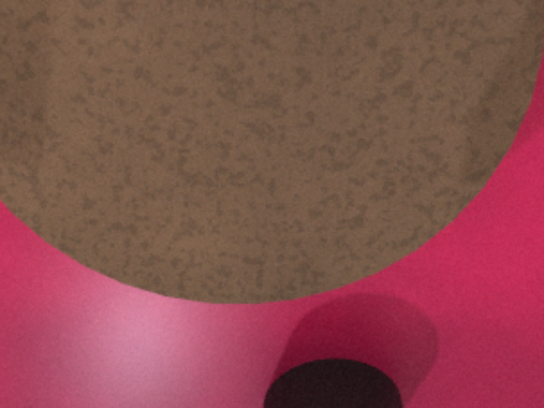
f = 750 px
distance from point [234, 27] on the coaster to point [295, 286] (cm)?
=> 5.5
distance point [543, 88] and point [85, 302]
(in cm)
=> 9.9
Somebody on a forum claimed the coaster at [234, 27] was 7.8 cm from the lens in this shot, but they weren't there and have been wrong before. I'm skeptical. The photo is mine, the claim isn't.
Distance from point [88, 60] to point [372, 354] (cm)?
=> 8.9
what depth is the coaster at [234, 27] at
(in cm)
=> 12.2
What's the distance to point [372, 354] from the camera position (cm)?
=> 16.8
